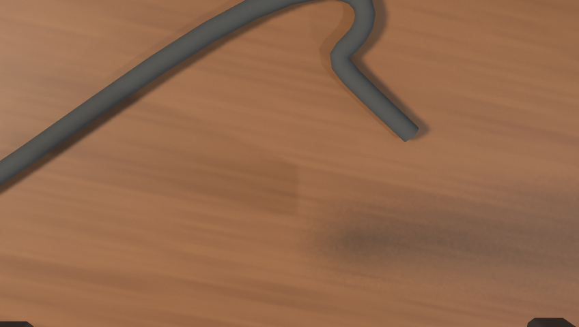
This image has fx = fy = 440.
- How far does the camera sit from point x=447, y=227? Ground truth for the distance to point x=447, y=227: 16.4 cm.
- 16.4 cm
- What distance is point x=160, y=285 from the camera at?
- 16.7 cm
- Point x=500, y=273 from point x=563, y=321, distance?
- 8.2 cm
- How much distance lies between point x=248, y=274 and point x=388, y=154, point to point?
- 6.9 cm
